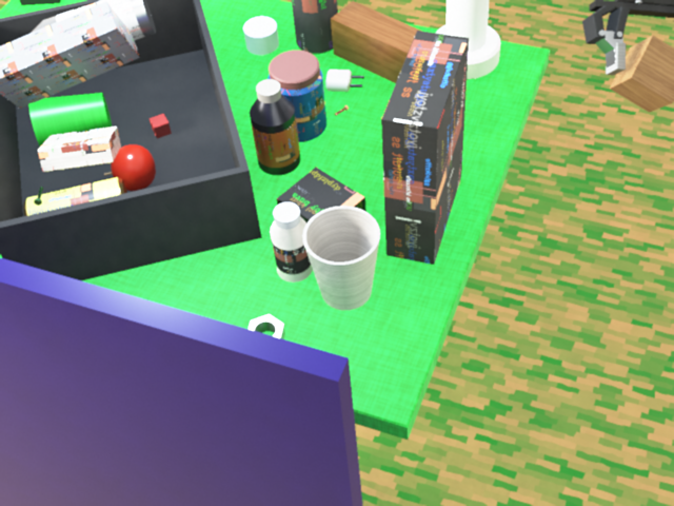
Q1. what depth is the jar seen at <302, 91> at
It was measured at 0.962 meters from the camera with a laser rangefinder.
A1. 0.962 meters

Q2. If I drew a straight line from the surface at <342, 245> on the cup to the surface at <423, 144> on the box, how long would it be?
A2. Around 0.139 meters

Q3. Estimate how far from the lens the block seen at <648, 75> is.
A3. Around 0.602 meters

